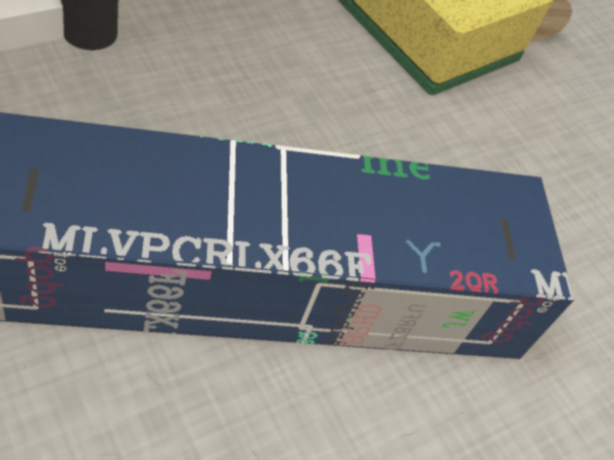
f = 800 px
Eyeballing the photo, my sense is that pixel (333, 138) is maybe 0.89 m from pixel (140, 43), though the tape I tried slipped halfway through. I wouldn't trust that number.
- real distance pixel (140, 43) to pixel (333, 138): 0.08 m.
